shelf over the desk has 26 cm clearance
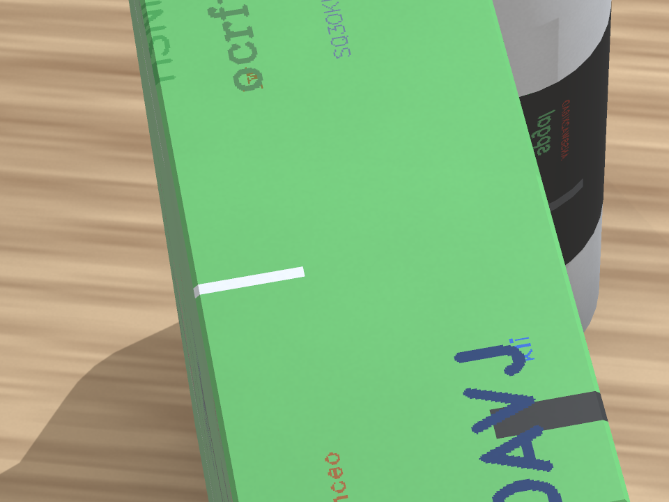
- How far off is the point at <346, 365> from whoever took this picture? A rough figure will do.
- Relative to the camera, the point at <346, 365> sits at a depth of 45 cm.
